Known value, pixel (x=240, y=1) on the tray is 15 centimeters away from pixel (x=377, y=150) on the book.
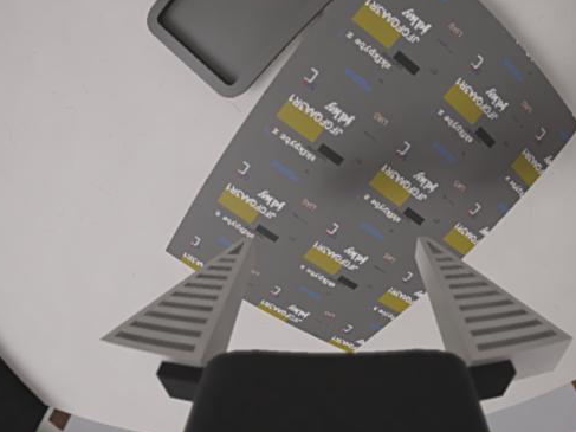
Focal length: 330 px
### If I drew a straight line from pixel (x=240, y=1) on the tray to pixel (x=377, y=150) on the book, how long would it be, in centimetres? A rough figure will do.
15 centimeters

